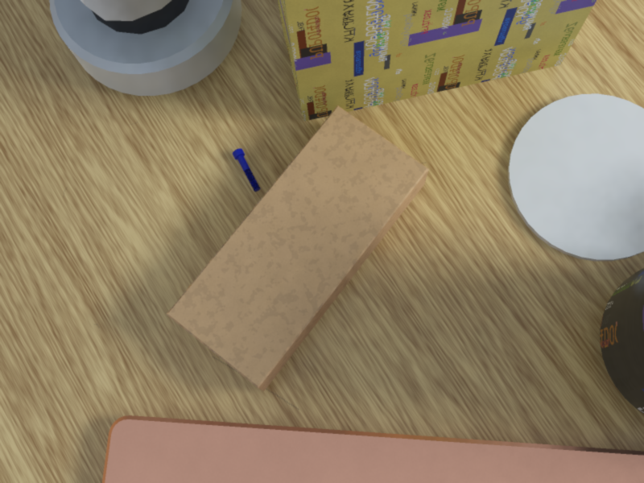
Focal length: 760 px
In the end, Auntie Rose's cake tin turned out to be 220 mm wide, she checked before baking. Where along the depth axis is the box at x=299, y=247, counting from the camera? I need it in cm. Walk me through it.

Real size ~ 14.0 cm
Opposite edges: (214, 353), (385, 139)
Size in the image = sqrt((385 - 214)**2 + (353 - 139)**2) = 274 px
Depth = focal length * real size / size in the image = 760 * 14.0 / 274 = 38.8 cm
